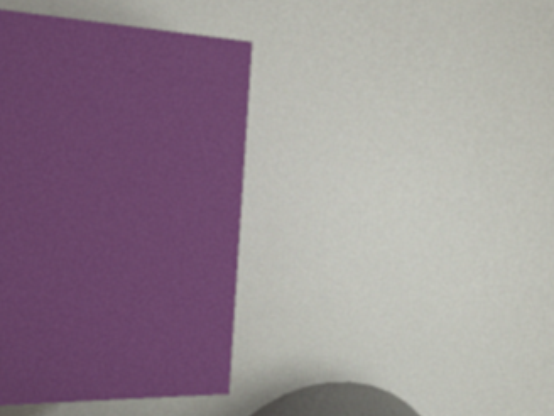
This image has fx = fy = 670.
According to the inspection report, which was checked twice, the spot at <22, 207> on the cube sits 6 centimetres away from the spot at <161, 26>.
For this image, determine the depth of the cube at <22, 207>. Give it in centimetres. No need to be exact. The camera is separated from the cube at <22, 207> by 9 centimetres.
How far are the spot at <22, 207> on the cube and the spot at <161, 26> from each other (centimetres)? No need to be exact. Between the spot at <22, 207> on the cube and the spot at <161, 26>, the distance is 6 centimetres.
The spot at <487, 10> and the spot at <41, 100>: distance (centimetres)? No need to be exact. A string stretched from the spot at <487, 10> to the spot at <41, 100> would measure 10 centimetres.
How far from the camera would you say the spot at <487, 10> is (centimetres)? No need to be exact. Relative to the camera, the spot at <487, 10> sits at a depth of 15 centimetres.
